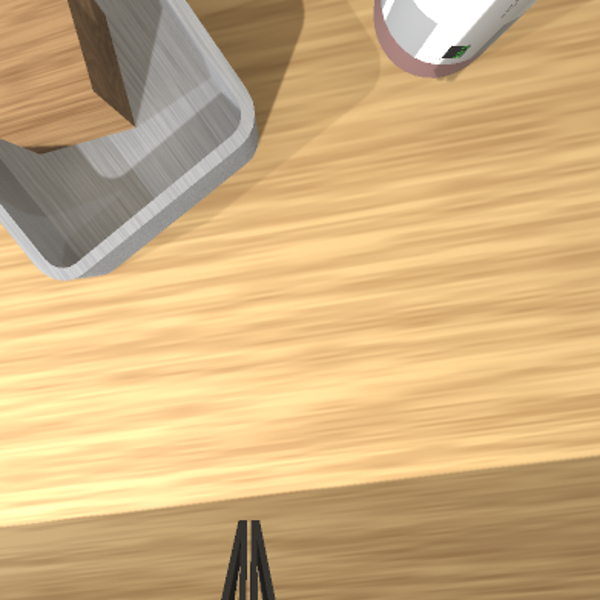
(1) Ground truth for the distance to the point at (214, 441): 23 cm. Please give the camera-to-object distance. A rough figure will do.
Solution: From what you told me, 23 cm.
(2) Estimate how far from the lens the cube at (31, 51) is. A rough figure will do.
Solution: The depth is 16 cm.
